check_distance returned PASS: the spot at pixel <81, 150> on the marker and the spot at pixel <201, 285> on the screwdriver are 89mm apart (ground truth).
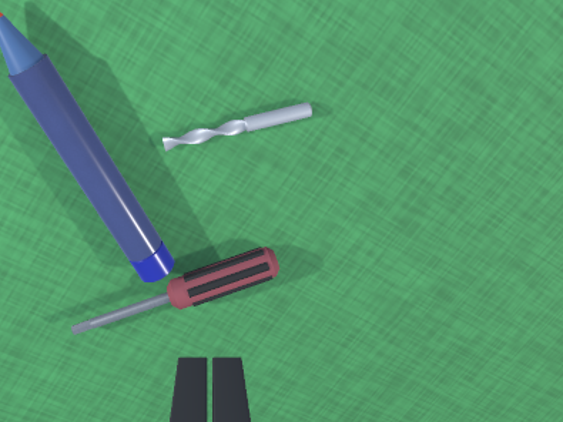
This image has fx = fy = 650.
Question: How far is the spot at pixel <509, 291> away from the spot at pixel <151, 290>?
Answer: 196mm

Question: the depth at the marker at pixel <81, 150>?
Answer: 263mm

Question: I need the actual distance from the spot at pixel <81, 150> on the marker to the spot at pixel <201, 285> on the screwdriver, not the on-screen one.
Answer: 89mm

